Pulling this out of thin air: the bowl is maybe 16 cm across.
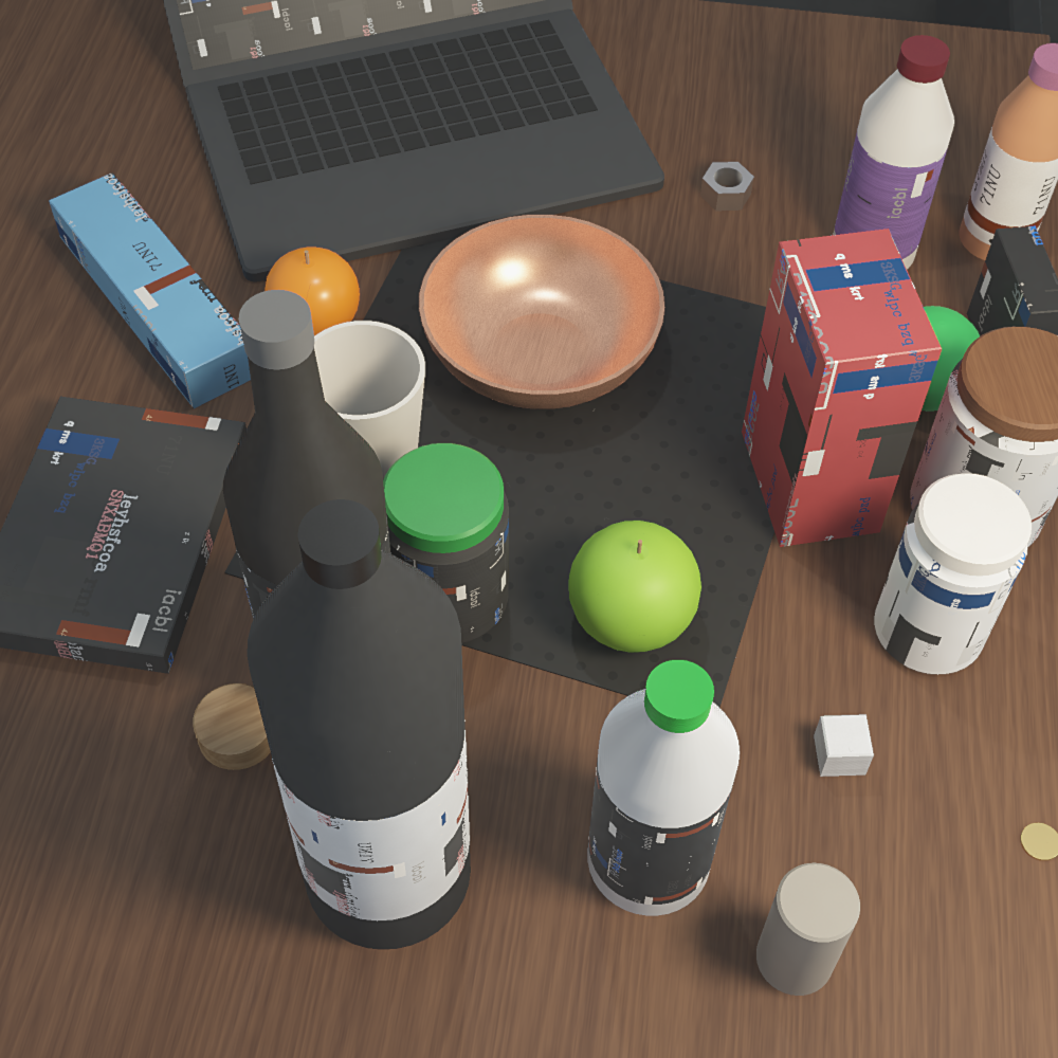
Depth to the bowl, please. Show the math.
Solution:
Physical size ~ 15.6 cm
Endpoints: (420, 312), (663, 312)
Size in pixels = 663 - 420 = 243 px
Focal length ~ 1580 px
Depth = focal length * physical size / size in pixels = 1580 * 15.6 / 243 = 101.4 cm
